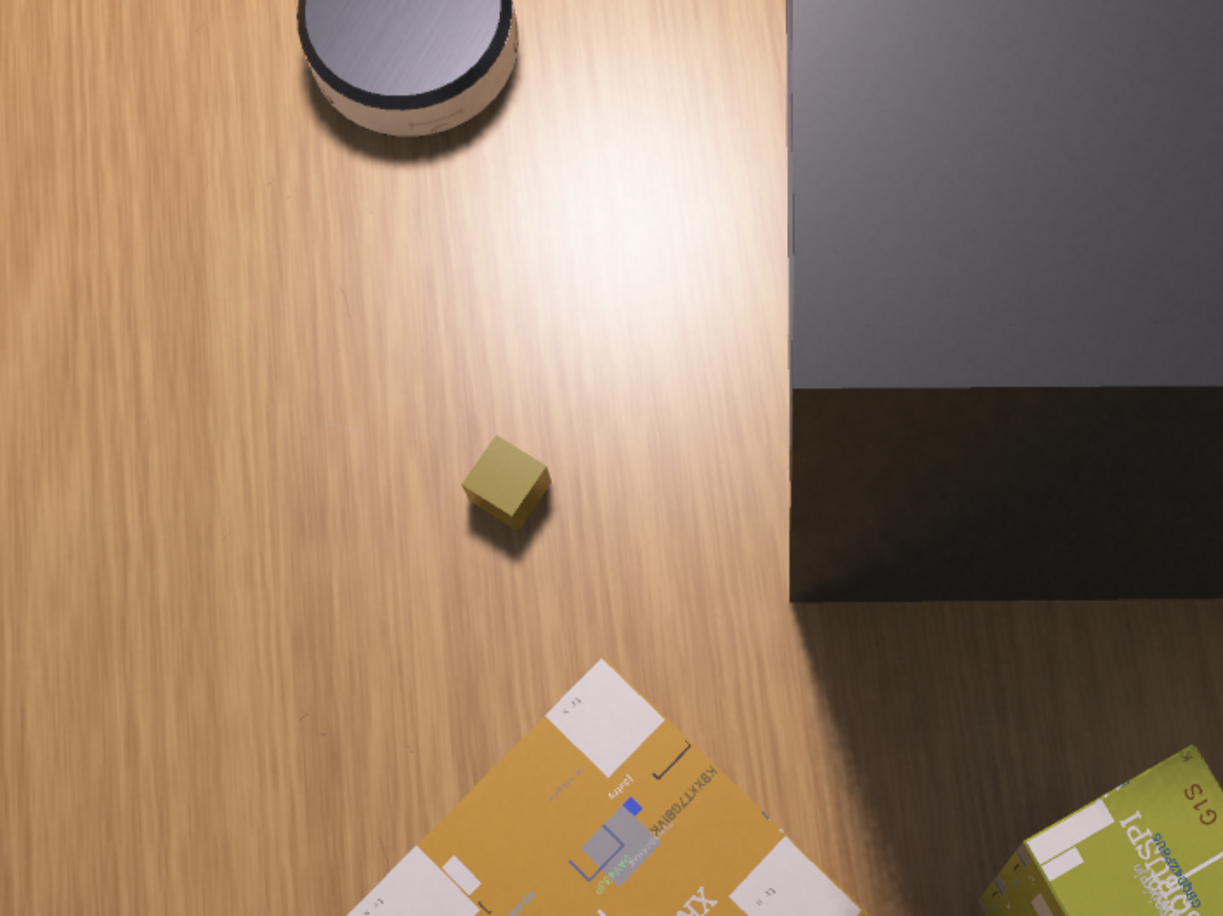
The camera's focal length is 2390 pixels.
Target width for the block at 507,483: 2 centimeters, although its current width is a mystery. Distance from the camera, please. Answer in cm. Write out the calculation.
True span ≈ 2.7 cm
Edges: (477, 463), (536, 502)
Span in pixels = √((536 - 477)² + (502 - 463)²) = 71 px
Depth = focal length × true span / span in pixels = 2390 × 2.7 / 71 = 90.9 cm
